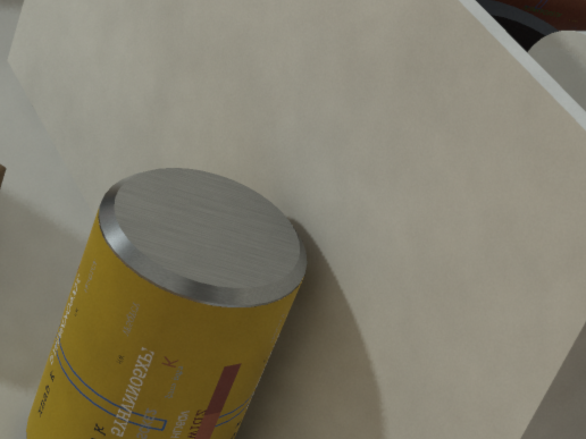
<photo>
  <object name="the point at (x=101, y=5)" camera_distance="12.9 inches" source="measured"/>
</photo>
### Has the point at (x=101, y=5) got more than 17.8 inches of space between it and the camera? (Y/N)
N

